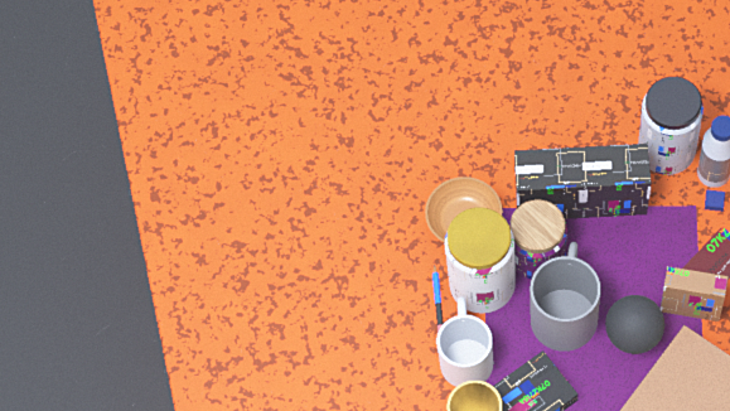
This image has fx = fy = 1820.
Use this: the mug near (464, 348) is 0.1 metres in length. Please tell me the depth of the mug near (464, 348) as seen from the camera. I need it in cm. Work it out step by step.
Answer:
Real span ≈ 10.0 cm (as stated)
Opposite edges: (458, 299), (469, 379)
Apparent span = √((469 - 458)² + (379 - 299)²) = 81 px
Distance = focal length · real span / apparent span = 1820 · 10.0 / 81 = 224.7 cm
